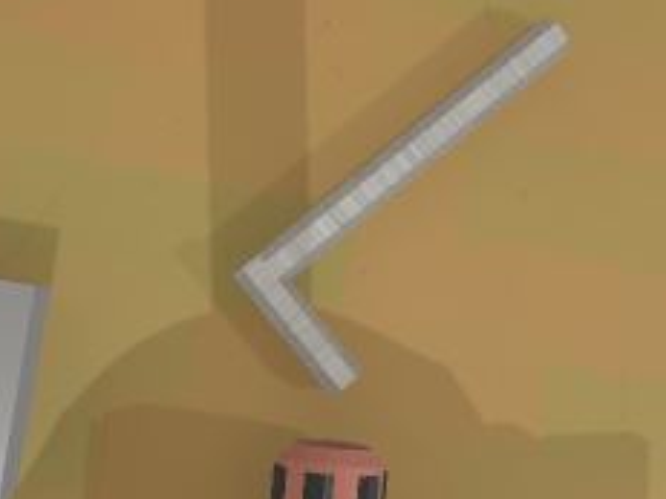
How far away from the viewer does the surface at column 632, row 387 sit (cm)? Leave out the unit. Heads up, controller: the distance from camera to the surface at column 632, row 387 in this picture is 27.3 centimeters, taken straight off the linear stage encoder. 27.3
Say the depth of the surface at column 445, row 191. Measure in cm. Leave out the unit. 26.7
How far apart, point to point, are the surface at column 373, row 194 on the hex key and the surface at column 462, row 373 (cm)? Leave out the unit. 4.5
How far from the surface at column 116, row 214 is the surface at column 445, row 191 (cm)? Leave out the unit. 7.3
